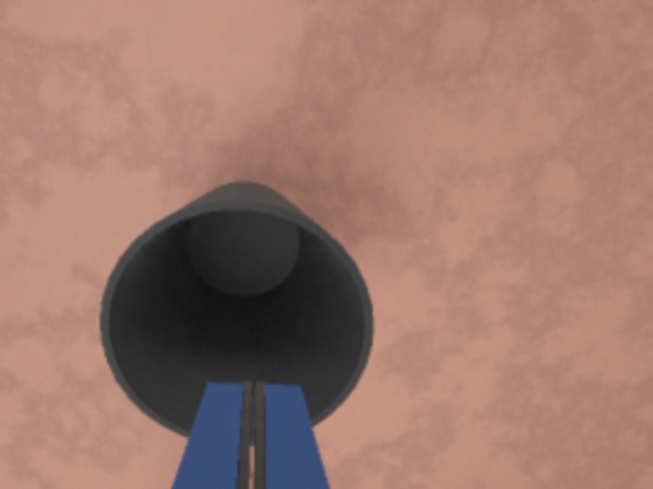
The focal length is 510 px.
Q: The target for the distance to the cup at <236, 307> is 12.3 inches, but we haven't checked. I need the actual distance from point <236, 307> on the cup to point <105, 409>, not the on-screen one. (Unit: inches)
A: 4.2
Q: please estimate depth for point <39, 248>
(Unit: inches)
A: 9.7
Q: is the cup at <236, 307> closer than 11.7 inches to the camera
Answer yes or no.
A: Yes.
